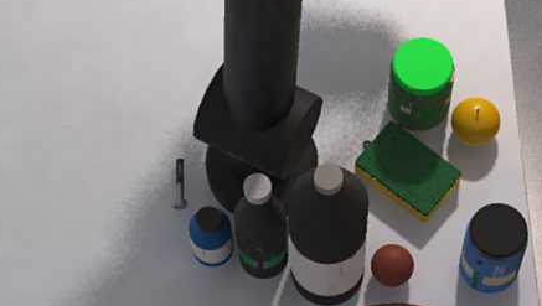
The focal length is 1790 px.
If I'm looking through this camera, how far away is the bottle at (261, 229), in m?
2.01 metres
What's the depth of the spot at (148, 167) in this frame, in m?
2.21 metres
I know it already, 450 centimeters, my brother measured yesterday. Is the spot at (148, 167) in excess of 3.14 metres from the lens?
yes
